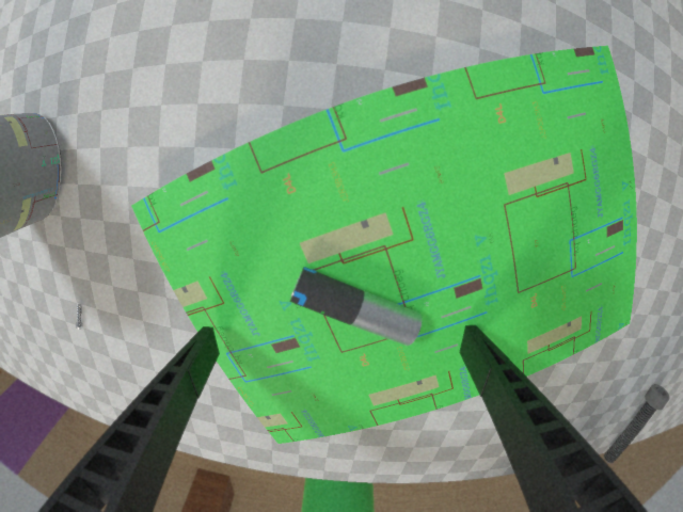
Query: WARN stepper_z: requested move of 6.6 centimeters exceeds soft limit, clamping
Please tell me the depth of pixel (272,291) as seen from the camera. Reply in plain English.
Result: Somewhere near 12.8 centimeters.
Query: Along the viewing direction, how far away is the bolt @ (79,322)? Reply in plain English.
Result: The depth is 15.7 centimeters.
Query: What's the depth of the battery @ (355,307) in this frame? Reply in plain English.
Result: 11.4 centimeters from the camera.
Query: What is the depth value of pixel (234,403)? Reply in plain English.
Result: Somewhere near 17.6 centimeters.
